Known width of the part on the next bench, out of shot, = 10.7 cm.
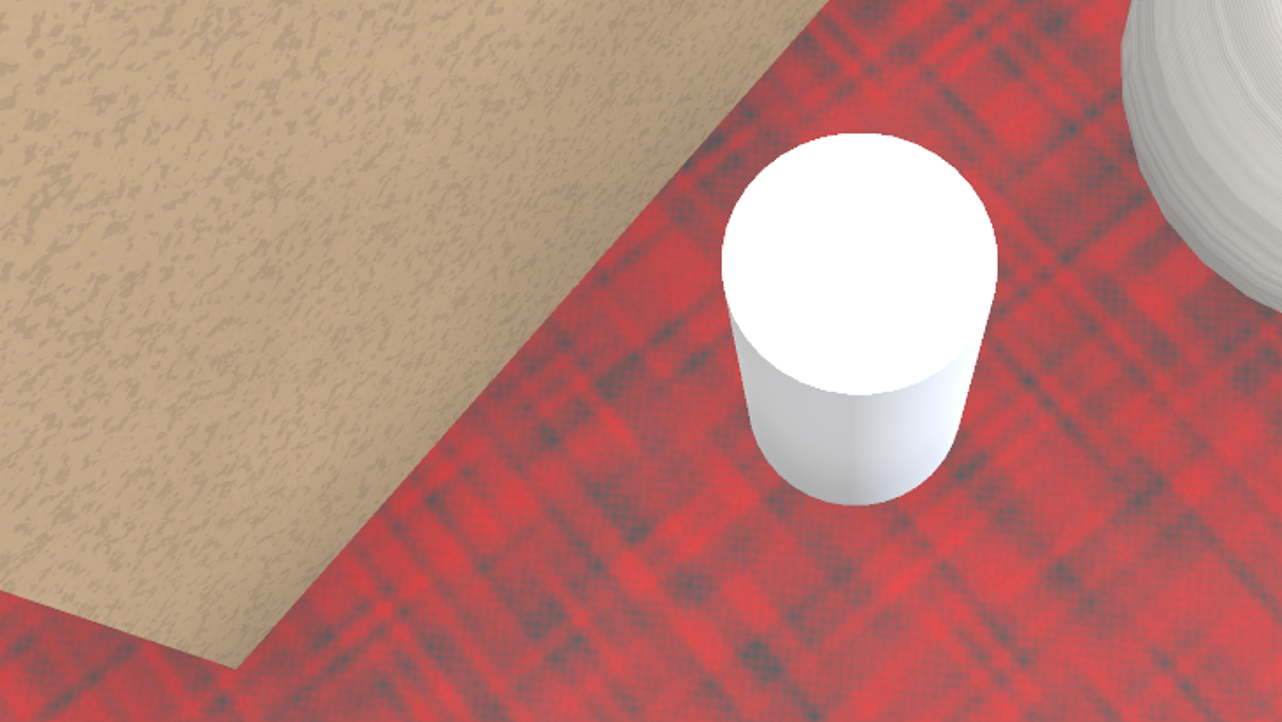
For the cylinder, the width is 2.9 cm.
